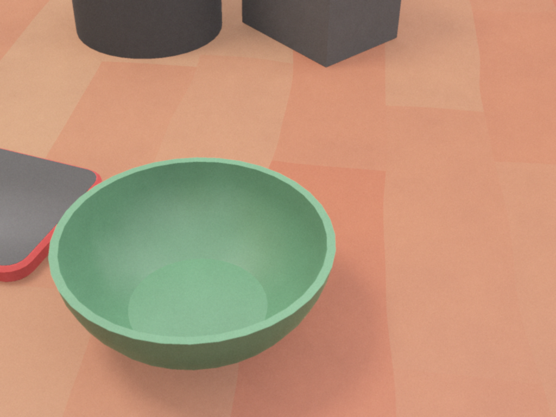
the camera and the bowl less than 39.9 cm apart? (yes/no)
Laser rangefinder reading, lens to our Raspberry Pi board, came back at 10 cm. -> Yes.
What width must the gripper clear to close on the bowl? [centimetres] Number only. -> 9.4
